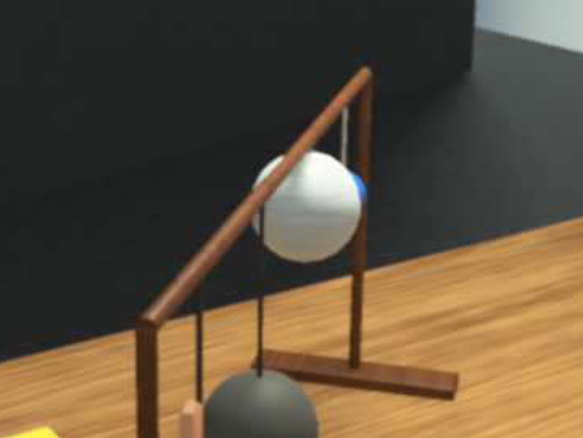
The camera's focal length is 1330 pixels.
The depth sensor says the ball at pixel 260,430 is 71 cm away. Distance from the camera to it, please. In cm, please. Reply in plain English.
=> The stated value is 71 cm.
